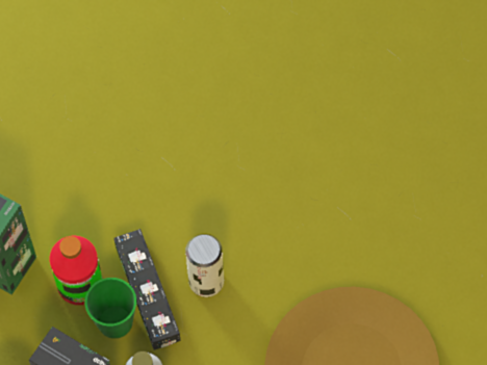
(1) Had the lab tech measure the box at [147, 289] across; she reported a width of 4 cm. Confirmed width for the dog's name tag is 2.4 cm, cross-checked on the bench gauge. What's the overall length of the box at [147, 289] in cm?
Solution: roughly 19 cm
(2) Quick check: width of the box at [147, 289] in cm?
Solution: 4 cm
